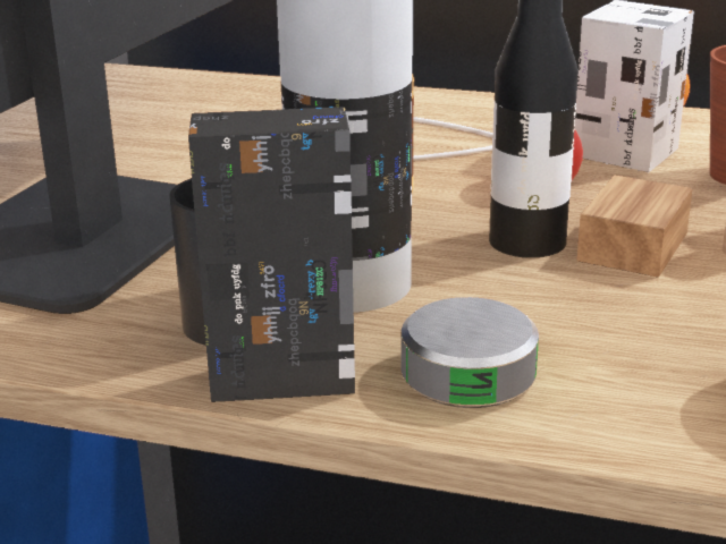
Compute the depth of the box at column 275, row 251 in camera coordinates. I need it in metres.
around 0.678 m
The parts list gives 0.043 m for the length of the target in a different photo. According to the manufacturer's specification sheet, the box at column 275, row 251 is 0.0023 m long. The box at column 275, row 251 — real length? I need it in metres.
Roughly 0.176 m. The 0.0023 m figure must have the wrong number or unit.
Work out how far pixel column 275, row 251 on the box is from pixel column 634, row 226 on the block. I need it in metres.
around 0.303 m
